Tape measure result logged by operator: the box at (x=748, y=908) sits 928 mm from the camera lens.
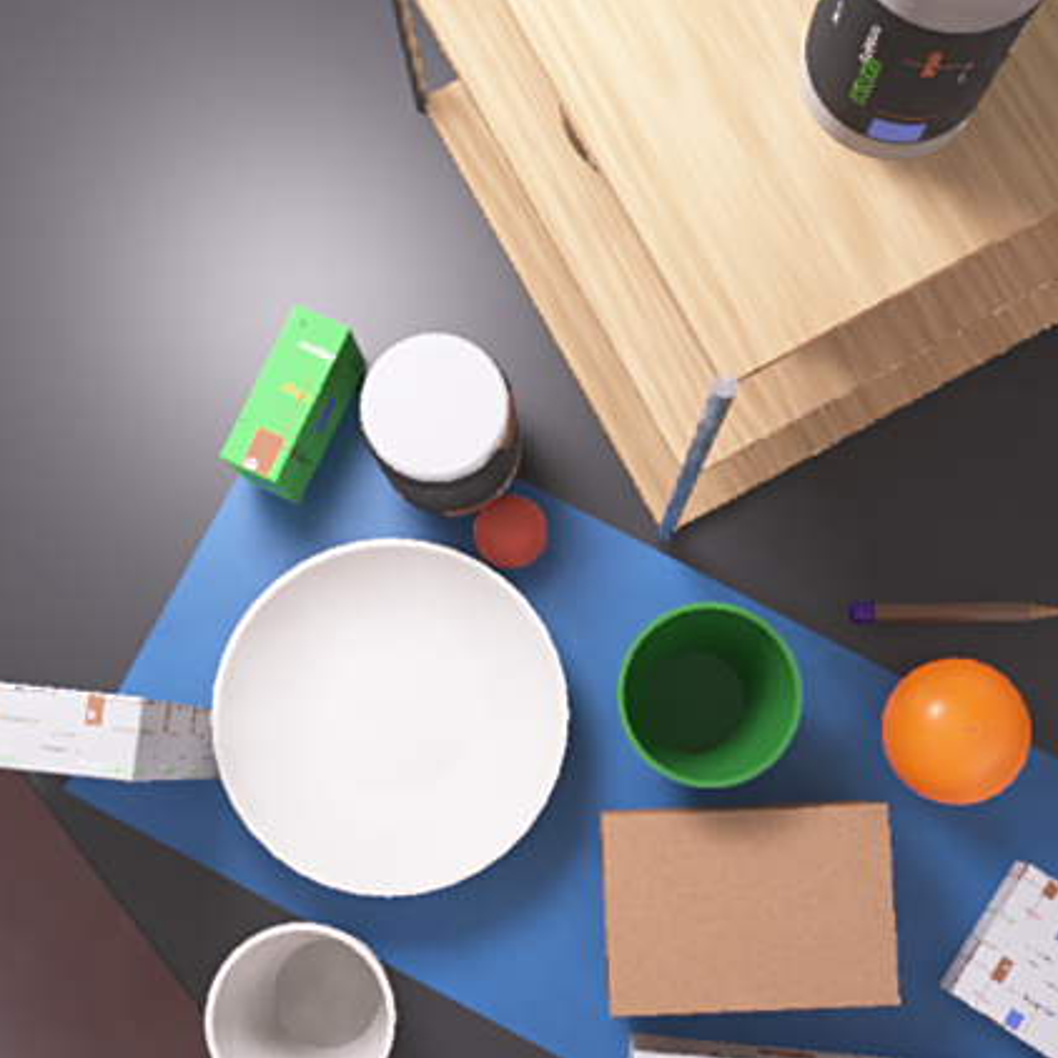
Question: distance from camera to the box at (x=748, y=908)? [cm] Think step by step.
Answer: Depth ≈ 92.8 cm (your figure)
So the depth is 92.8 cm.
